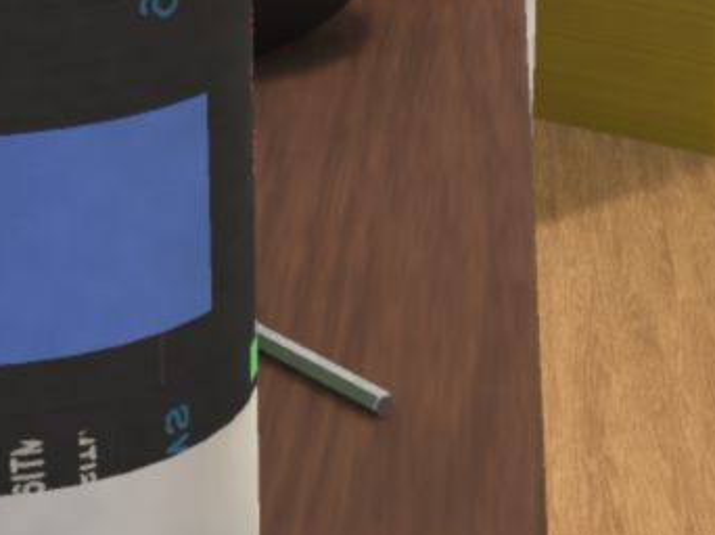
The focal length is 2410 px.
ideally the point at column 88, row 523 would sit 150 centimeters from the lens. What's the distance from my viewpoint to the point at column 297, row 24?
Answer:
~61.6 centimeters
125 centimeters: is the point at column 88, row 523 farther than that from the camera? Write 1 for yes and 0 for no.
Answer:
0
